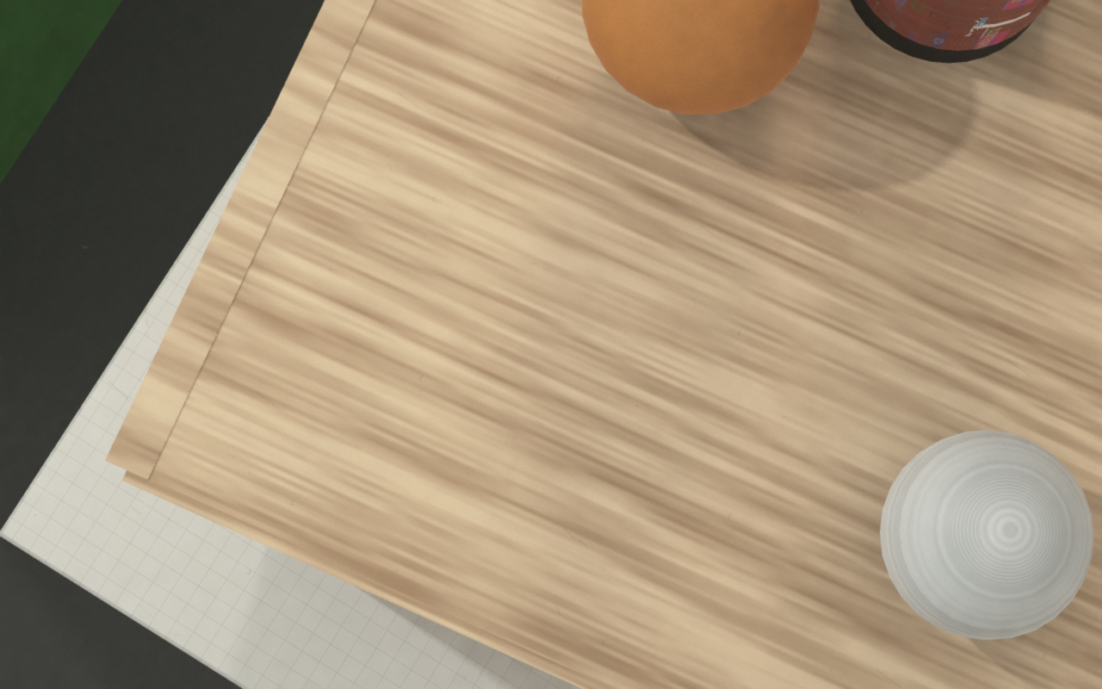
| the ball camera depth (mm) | 578 |
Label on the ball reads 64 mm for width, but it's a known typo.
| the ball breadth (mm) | 60 |
